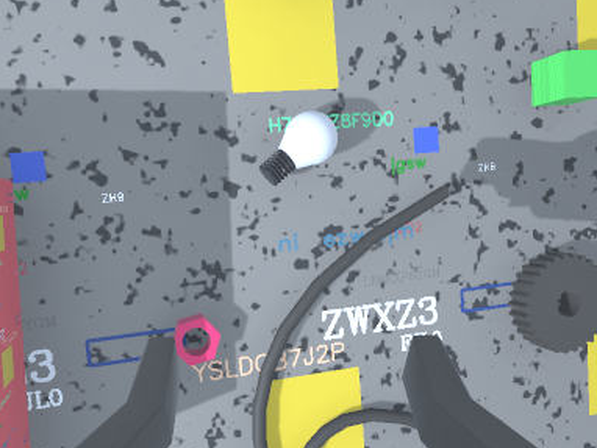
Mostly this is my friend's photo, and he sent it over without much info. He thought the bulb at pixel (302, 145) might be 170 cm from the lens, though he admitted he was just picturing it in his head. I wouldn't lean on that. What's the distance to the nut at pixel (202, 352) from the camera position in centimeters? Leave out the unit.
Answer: 22.5
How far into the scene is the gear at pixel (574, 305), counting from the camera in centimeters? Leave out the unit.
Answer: 27.7
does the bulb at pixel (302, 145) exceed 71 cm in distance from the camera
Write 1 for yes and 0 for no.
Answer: 0
